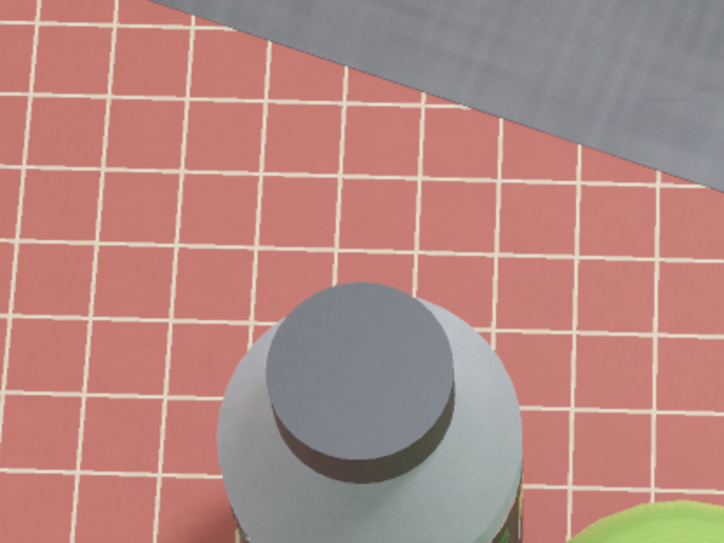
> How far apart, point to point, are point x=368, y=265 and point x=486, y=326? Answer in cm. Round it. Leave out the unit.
3
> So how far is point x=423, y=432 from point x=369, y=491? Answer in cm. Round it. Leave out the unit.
2
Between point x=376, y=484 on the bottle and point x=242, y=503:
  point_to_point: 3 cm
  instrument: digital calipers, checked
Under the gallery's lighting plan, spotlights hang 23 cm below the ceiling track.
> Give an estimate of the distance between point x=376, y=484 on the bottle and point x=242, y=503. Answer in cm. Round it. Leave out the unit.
3
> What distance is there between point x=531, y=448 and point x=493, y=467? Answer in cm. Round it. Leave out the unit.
9
